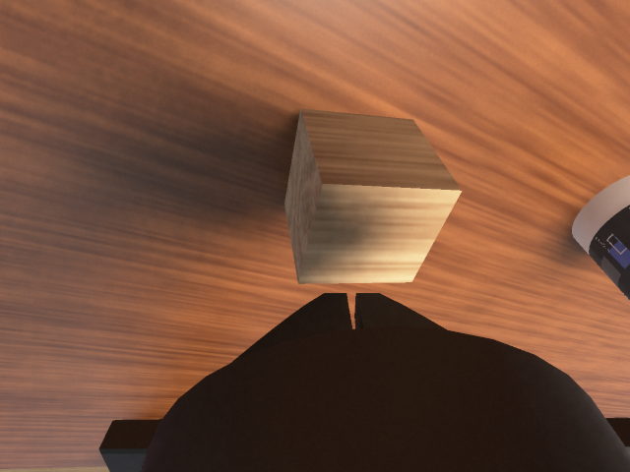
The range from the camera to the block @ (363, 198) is 11.9 centimeters.
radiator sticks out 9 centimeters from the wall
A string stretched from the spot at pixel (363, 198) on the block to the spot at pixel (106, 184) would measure 10.2 centimeters.
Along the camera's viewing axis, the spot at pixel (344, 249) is 13.4 centimeters out.
